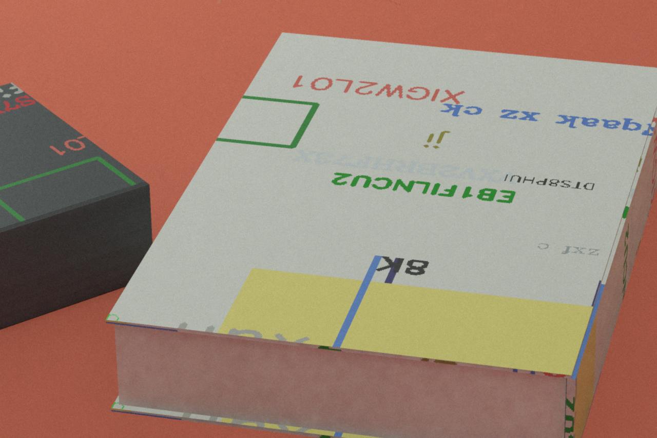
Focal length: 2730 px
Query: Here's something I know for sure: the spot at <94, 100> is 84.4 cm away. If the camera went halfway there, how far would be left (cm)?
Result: 42.2
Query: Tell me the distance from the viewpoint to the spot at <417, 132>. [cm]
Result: 76.3
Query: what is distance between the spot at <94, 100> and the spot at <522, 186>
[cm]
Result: 16.8
